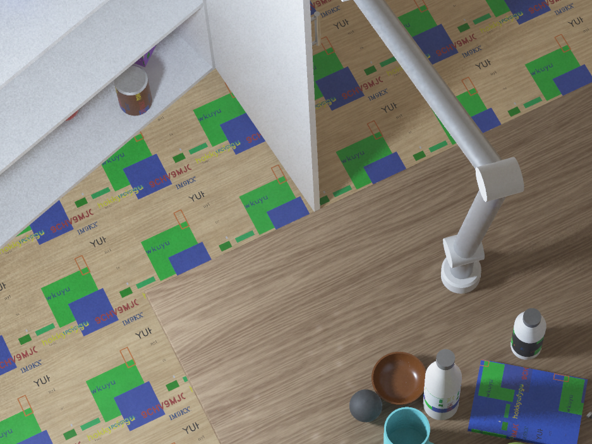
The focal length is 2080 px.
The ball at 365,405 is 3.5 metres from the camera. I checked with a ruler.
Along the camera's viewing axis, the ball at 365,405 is 3.5 metres out.
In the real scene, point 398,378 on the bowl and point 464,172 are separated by 0.4 metres, point to point.
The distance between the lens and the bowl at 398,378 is 3.6 metres.
